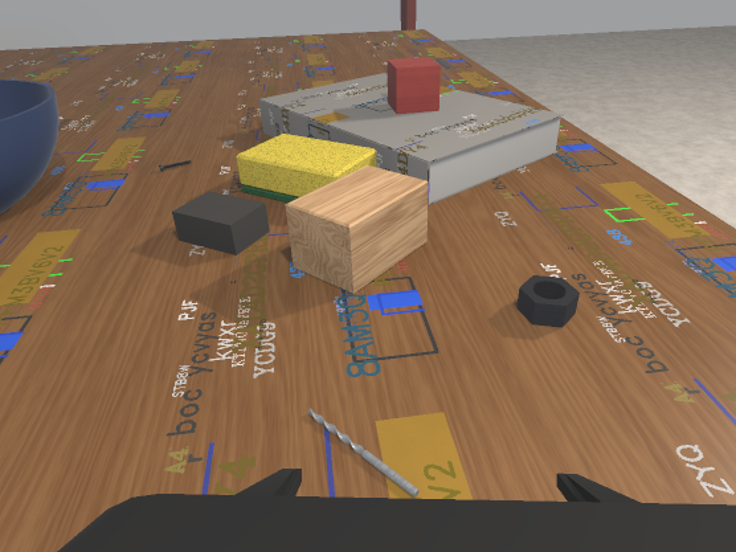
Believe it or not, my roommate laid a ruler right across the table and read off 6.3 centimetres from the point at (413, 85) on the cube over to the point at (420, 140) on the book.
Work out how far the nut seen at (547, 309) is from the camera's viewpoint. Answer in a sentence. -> Seen from the camera, the nut seen at (547, 309) lies at a depth of 20.3 centimetres.
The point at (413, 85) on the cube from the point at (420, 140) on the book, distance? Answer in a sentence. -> The segment joining the point at (413, 85) on the cube and the point at (420, 140) on the book has a length of 6.3 centimetres.
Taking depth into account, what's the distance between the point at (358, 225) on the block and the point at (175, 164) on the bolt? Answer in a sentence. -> A straight line from the point at (358, 225) on the block to the point at (175, 164) on the bolt would be 20.4 centimetres long.
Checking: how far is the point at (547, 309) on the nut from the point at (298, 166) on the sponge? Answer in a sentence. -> Going straight from the point at (547, 309) on the nut to the point at (298, 166) on the sponge covers 16 centimetres.
